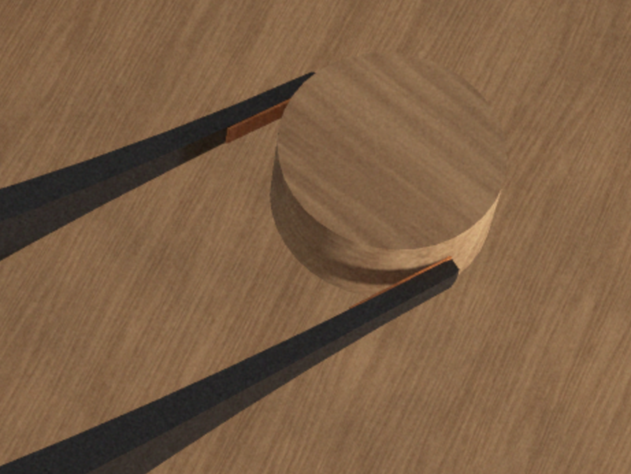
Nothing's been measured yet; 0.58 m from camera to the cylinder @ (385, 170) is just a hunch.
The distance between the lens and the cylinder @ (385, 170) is 0.497 m.
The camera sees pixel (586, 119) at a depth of 1.675 m.
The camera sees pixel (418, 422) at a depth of 1.574 m.
